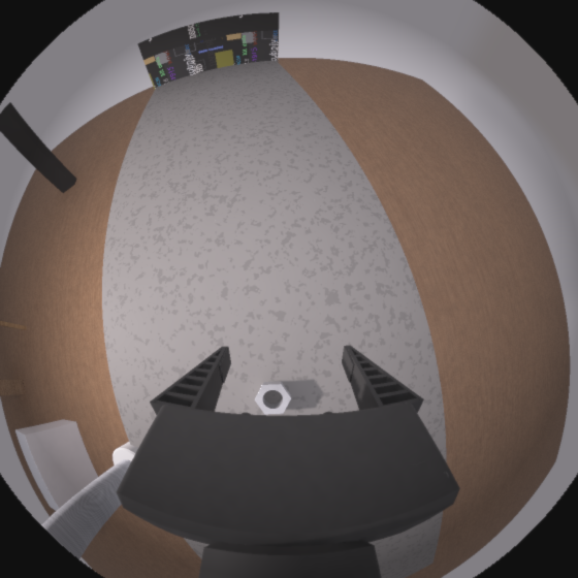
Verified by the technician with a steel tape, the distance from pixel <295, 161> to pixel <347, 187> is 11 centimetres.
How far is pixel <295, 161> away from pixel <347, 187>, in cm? 11 centimetres
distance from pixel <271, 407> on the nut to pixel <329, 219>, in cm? about 28.8 centimetres
